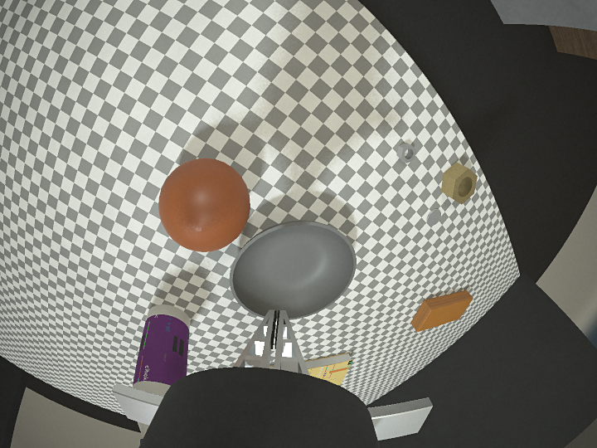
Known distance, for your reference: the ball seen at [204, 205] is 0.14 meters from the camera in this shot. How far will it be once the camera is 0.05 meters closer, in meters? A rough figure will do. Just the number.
0.09
